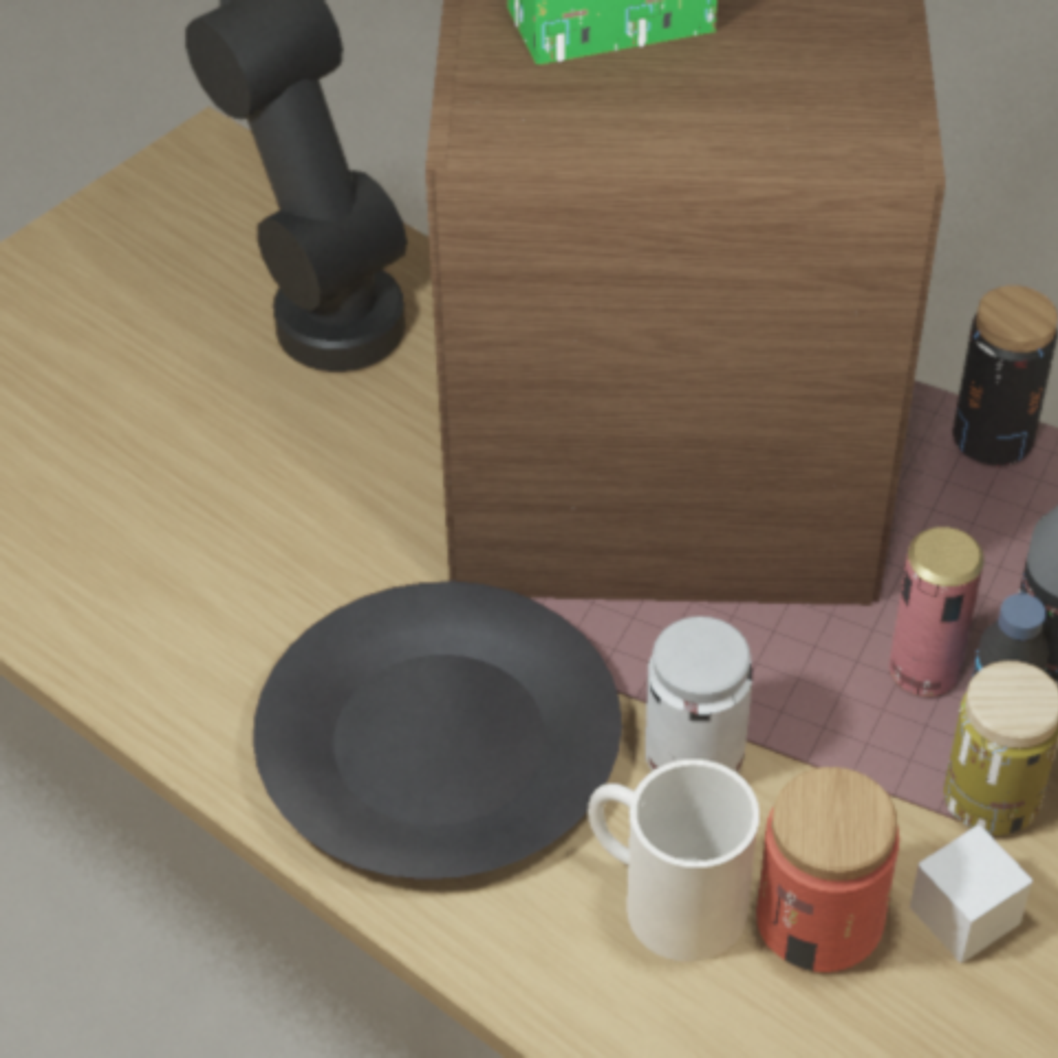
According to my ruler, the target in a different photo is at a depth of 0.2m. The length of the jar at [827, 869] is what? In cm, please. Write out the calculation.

Distance ~ 152.6 cm
Edges: (815, 971), (841, 767)
Size in pixels = sqrt((841 - 815)**2 + (971 - 767)**2) = 206 px
Focal length ~ 2350 px
Real size = distance * size in pixels / focal length = 152.6 * 206 / 2350 = 13.4 cm
